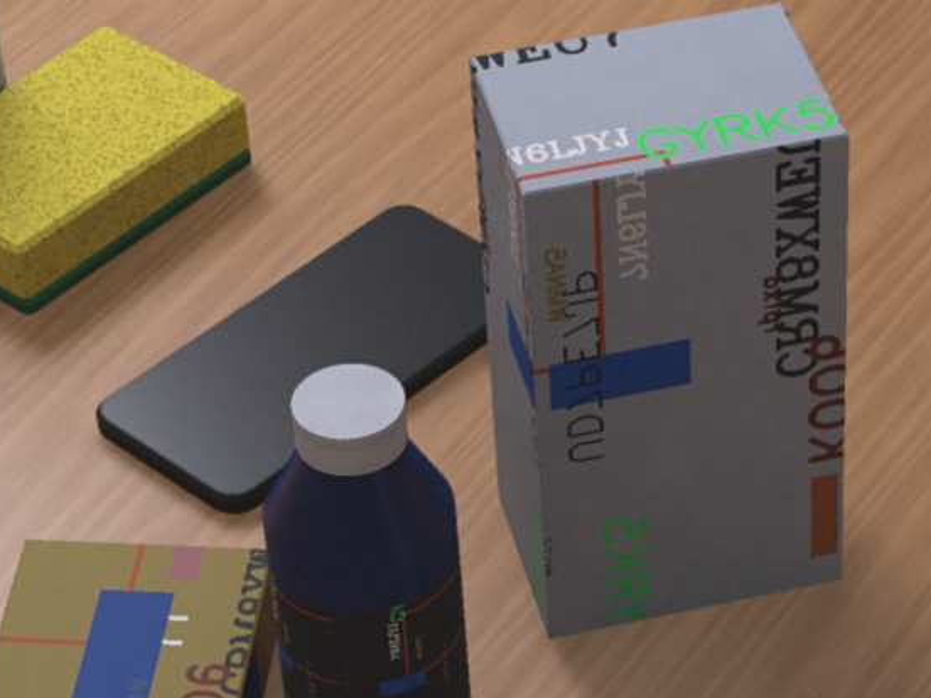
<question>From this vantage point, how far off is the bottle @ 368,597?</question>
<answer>102.4 centimeters</answer>
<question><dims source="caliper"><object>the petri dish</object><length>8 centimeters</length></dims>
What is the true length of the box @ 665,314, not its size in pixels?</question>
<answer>17.7 centimeters</answer>
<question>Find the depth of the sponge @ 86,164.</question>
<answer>125.3 centimeters</answer>
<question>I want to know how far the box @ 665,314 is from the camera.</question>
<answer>105.4 centimeters</answer>
